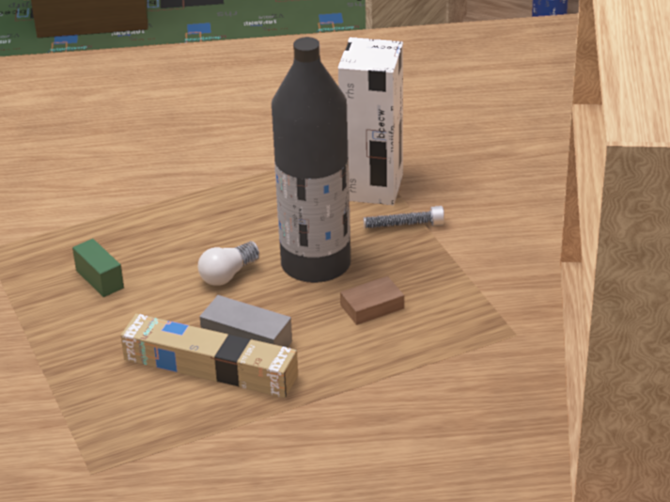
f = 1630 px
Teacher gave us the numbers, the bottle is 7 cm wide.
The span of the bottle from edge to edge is 7 cm.
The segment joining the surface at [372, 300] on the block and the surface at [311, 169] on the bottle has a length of 14 cm.
